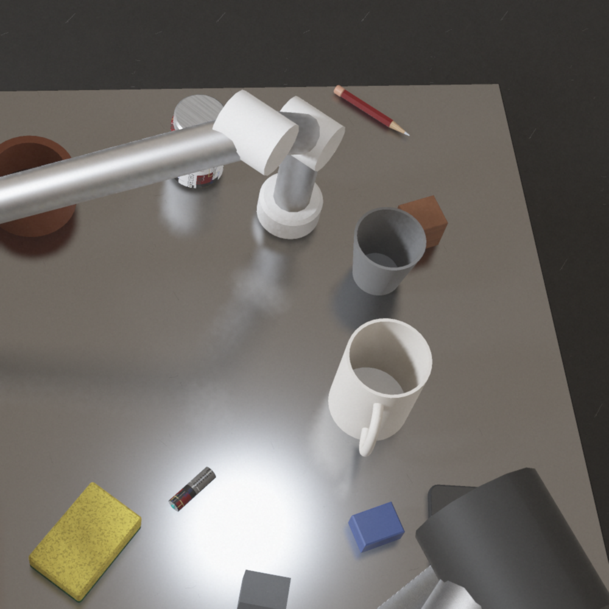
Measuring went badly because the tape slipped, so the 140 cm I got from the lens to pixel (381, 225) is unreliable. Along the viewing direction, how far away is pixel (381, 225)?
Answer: ~134.7 cm
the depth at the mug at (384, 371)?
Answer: ~131.8 cm
